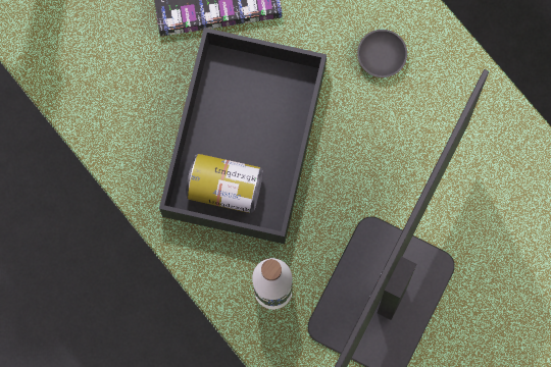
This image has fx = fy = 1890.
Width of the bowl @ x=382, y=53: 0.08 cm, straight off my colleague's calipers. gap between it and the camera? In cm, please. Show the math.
0.08 cm can't be right, so I'll go by the picture.
Actual size ≈ 7.9 cm
Endpoints: (357, 53), (406, 53)
Size in the image = 406 - 357 = 49 px
Distance from the camera = focal length · actual size / size in the image = 1890 · 7.9 / 49 = 304.7 cm
